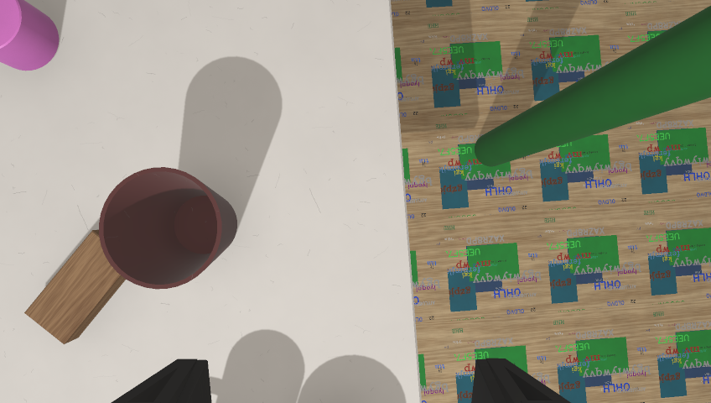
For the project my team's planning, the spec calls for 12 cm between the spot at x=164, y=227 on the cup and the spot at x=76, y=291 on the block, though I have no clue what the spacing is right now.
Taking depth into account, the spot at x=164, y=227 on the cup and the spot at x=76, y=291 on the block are 8.9 cm apart.
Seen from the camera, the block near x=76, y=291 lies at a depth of 37.3 cm.
